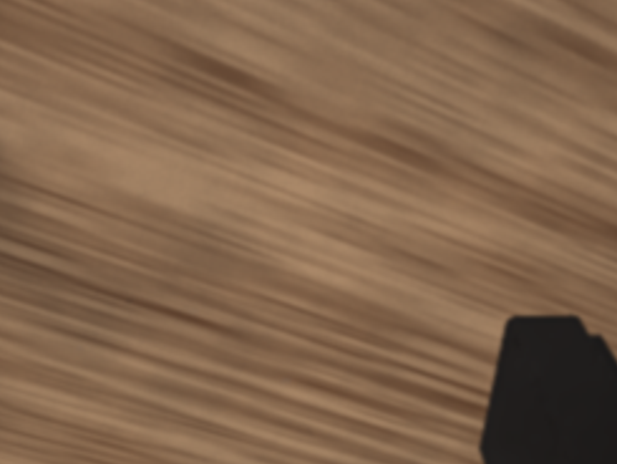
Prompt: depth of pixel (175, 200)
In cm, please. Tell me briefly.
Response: Close to 26.3 cm.

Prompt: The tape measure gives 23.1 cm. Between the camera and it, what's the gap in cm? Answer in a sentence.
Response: It's 23.1 cm away.

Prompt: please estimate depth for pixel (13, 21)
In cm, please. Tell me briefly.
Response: Depth: 19.6 cm.

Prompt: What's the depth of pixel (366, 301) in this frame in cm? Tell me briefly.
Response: 26.1 cm.

